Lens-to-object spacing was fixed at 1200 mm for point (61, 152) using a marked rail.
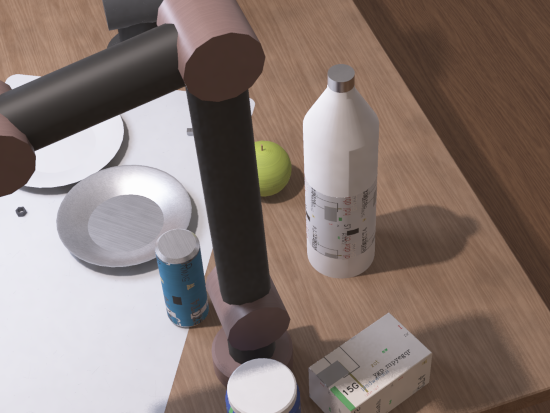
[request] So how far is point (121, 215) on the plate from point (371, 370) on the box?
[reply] I get 328 mm.
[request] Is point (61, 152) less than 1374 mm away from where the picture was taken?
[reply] yep
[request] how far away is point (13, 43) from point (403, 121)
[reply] I get 472 mm.
